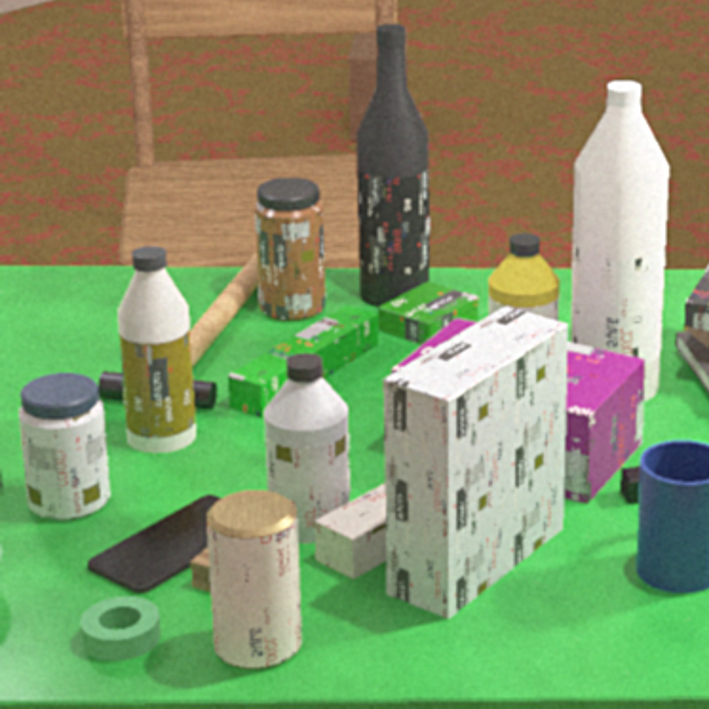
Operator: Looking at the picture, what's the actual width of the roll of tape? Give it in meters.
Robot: The roll of tape: about 0.06 m.
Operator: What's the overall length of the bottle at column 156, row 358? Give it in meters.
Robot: Probably 0.19 m.
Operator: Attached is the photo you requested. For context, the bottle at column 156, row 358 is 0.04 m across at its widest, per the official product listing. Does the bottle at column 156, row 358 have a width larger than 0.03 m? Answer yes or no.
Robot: yes
